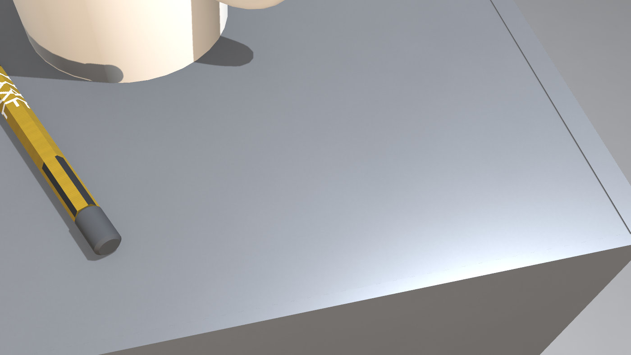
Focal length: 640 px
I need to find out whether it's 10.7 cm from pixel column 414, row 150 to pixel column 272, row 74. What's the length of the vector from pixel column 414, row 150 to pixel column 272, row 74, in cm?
5.9
